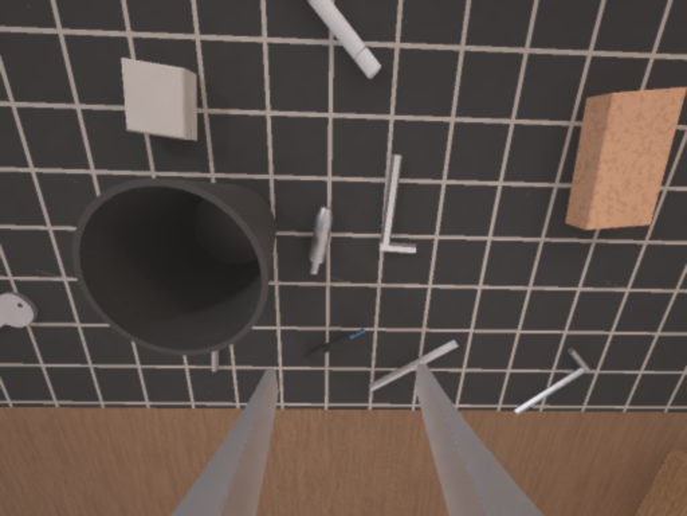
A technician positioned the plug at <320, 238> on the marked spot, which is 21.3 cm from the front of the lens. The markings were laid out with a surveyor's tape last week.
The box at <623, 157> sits 18.9 cm from the camera.
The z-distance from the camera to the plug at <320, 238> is 21.3 cm.
